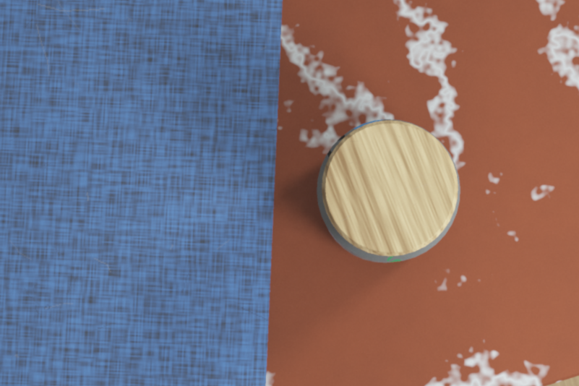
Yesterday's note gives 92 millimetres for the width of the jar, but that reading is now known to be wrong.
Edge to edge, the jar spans 78 millimetres.
